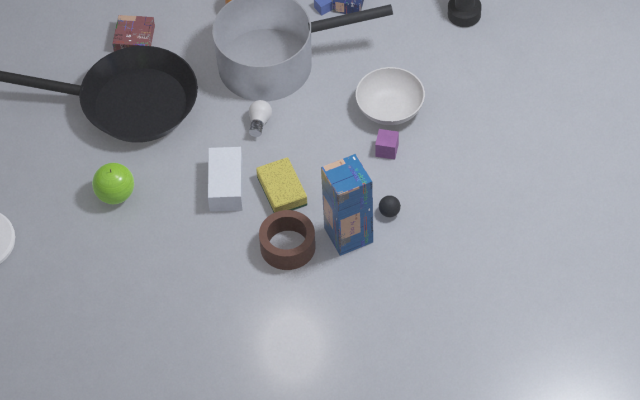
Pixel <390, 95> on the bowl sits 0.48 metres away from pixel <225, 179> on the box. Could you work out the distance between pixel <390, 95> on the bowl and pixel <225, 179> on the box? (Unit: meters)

0.48 metres

